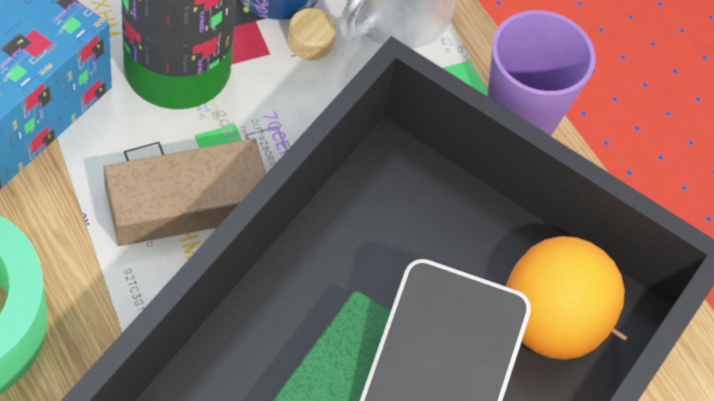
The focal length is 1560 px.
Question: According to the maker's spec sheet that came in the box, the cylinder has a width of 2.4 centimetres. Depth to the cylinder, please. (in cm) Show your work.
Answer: Physical span = 2.4 cm (as stated)
Endpoints: (288, 34), (334, 34)
Apparent span = 334 - 288 = 46 px
Distance from the camera = focal length * physical span / apparent span = 1560 * 2.4 / 46 = 81.4 cm
